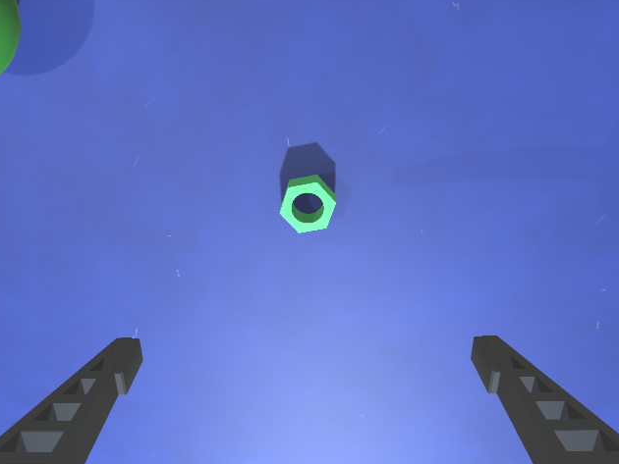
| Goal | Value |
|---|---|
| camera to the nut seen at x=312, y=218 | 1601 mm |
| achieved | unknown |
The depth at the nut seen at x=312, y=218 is 251 mm.
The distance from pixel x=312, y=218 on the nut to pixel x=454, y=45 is 108 mm.
